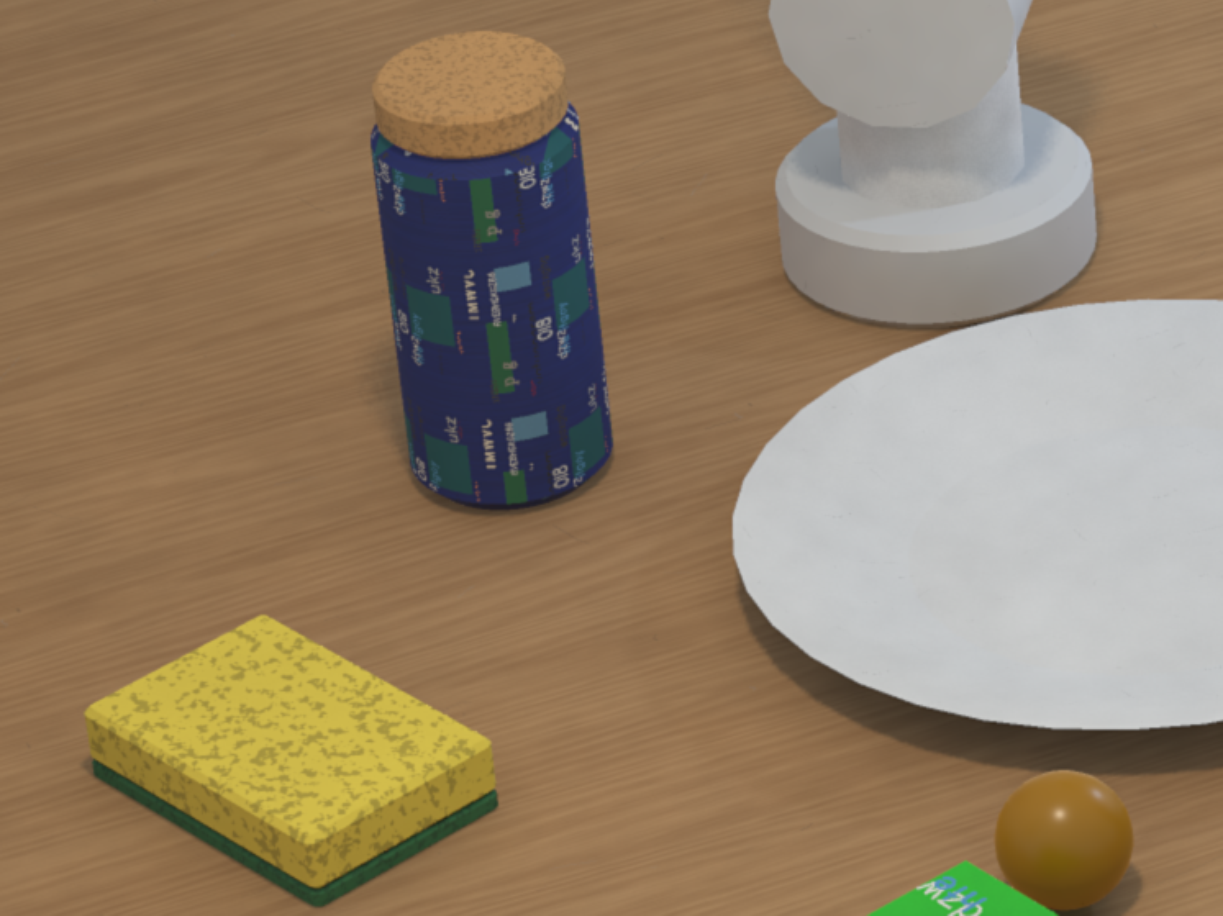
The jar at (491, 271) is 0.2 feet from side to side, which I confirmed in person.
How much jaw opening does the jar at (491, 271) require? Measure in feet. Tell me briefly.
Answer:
Based on your figure, 0.2 feet.
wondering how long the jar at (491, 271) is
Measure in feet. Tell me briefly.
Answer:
It's 0.5 feet long.
